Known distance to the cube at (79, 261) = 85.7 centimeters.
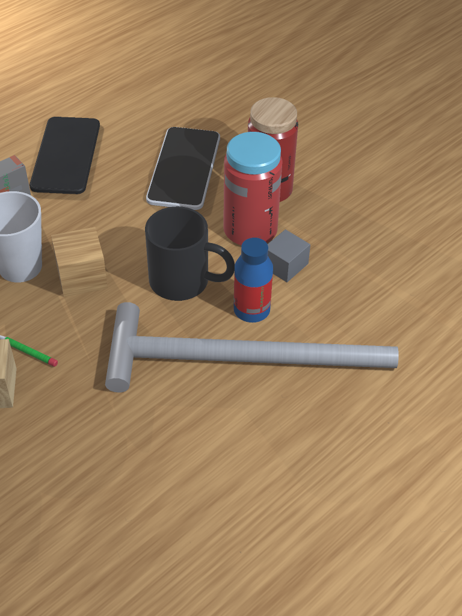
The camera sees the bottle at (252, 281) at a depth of 82.5 centimeters.
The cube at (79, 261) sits 85.7 centimeters from the camera.
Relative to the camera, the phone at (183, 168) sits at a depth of 99.6 centimeters.
